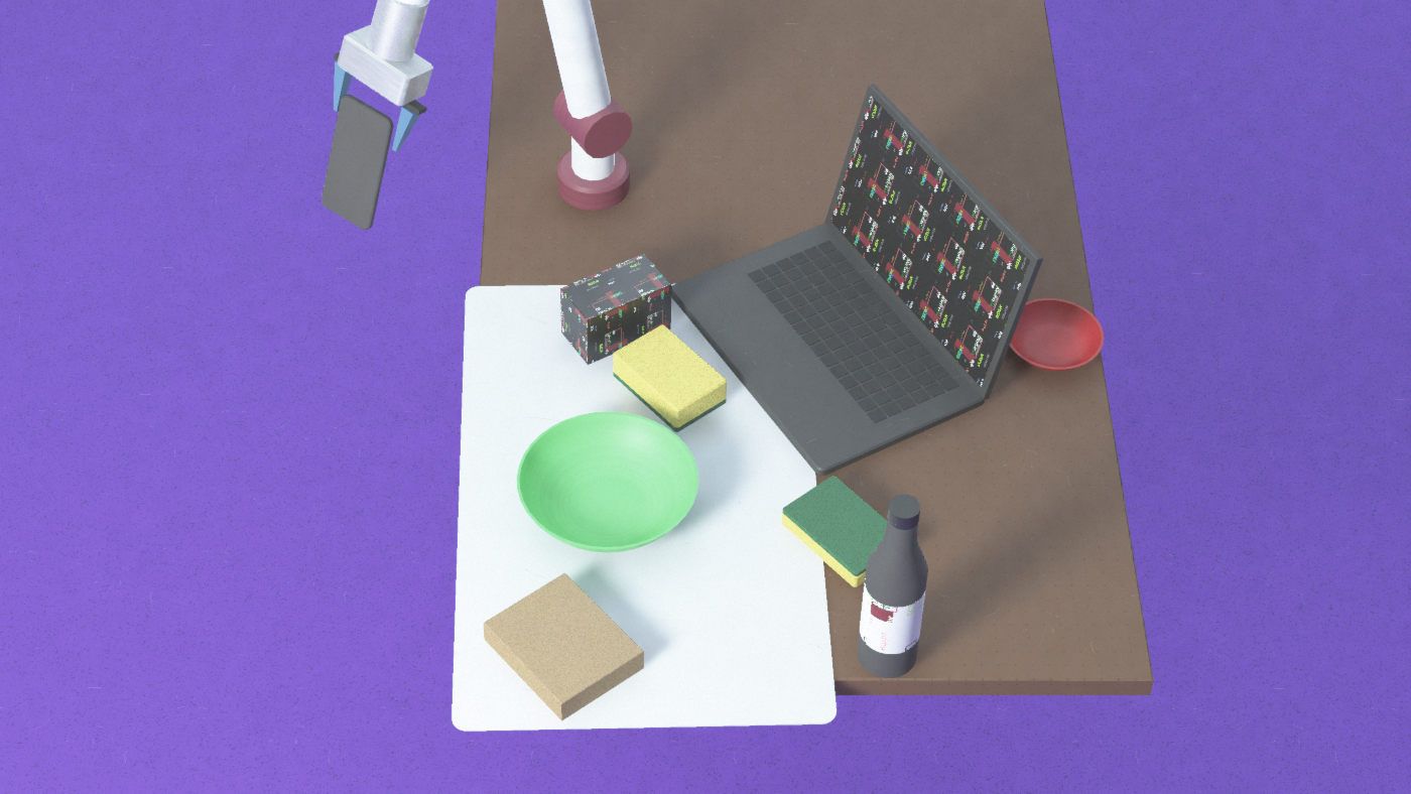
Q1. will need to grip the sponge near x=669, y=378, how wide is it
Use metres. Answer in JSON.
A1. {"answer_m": 0.08}

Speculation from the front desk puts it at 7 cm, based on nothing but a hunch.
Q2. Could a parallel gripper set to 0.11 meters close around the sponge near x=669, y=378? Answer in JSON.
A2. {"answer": true}

